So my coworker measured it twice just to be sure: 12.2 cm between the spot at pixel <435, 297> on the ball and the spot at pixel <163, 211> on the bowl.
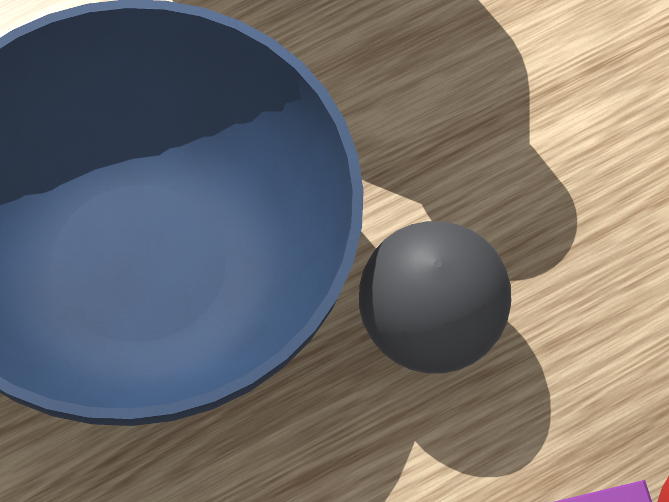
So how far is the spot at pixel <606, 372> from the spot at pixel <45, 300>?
approximately 20.5 cm
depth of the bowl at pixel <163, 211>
approximately 88.7 cm
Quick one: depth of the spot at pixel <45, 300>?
approximately 87.1 cm
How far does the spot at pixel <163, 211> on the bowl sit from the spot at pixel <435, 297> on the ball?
12.2 cm
